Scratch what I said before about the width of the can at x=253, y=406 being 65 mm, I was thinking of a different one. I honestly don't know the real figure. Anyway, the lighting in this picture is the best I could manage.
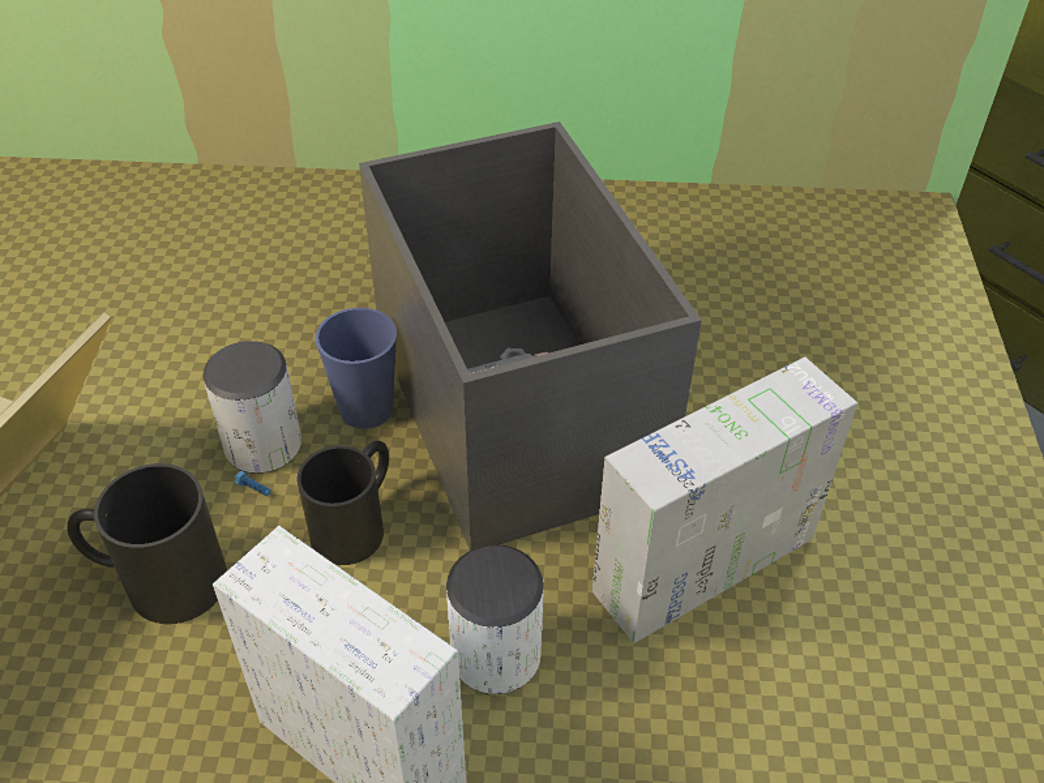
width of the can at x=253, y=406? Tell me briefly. About 71 mm across.
